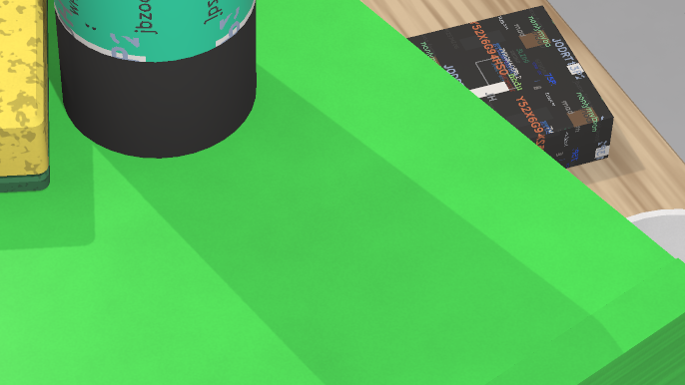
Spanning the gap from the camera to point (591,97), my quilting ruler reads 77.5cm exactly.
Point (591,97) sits 77.5cm from the camera.
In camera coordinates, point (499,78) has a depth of 78cm.
